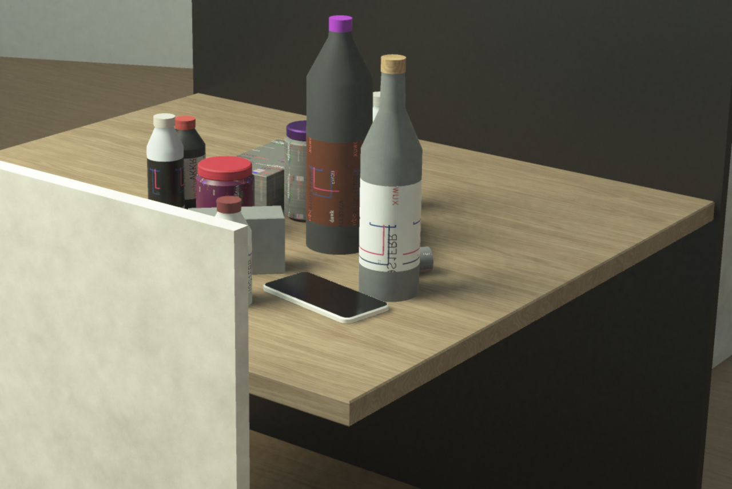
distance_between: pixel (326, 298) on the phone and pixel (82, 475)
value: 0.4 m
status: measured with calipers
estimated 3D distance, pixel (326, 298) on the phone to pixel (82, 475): 0.4 m
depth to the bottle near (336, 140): 2.14 m
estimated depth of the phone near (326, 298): 2.02 m
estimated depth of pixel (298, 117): 2.81 m
